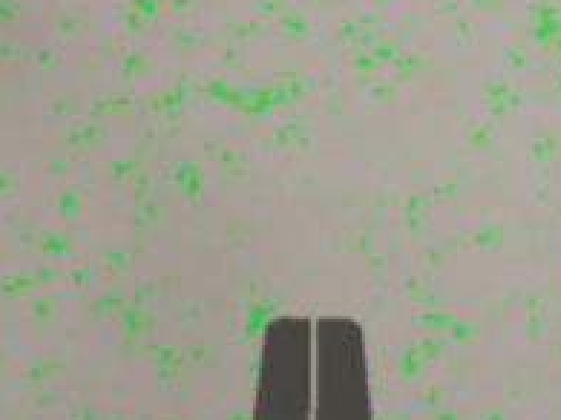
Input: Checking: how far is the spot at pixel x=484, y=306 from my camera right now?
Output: 0.212 m
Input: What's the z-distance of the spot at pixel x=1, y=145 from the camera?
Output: 0.218 m
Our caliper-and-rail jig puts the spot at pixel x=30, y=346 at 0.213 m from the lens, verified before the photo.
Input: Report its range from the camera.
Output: 0.213 m
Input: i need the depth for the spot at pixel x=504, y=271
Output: 0.213 m
